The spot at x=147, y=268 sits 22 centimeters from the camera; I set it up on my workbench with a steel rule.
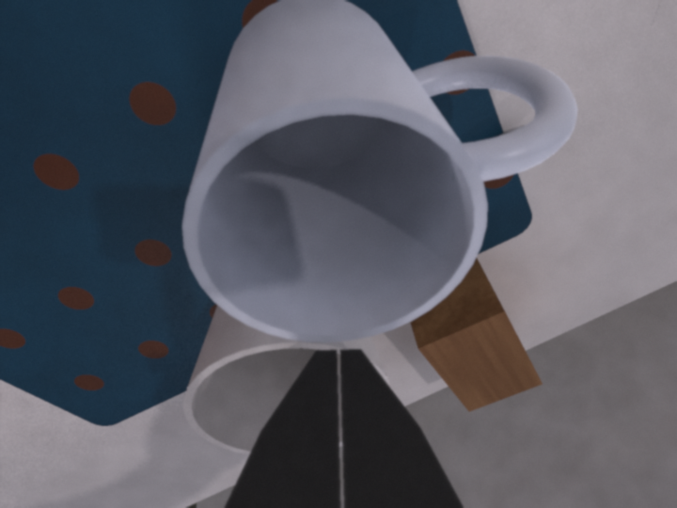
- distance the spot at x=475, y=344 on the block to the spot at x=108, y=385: 22.4 centimeters
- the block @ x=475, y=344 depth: 21.9 centimeters
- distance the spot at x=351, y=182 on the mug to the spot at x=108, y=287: 14 centimeters
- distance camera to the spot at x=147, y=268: 22 centimeters
